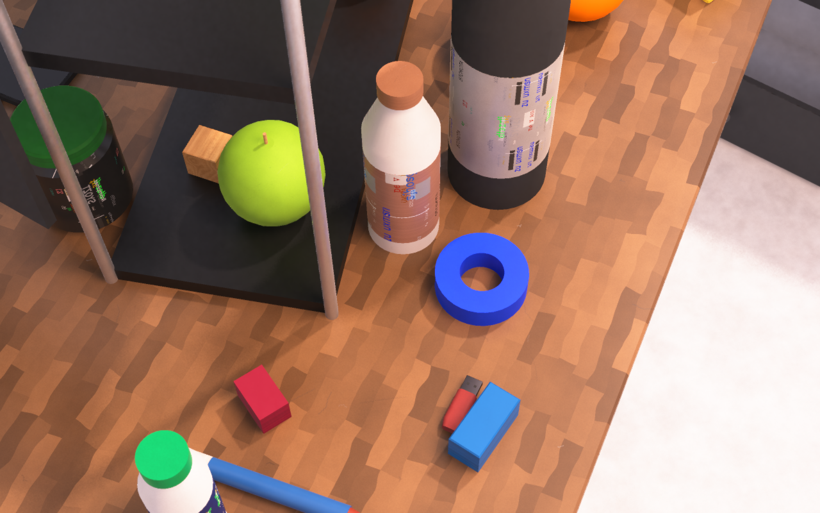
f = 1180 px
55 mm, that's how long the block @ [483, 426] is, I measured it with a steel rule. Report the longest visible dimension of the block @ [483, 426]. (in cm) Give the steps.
Physical span ≈ 5.5 cm (given)
There's nothing to calculate: the length is 5.5 cm.
